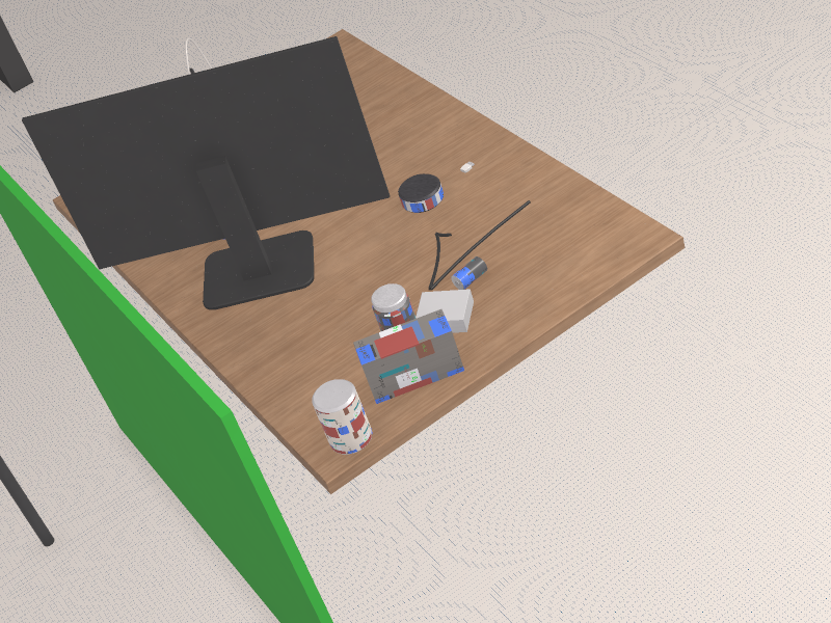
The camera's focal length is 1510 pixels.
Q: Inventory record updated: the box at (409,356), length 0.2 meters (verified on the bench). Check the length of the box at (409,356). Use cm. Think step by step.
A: Real span ~ 20.0 cm (as stated)
Answer: 20.0 cm
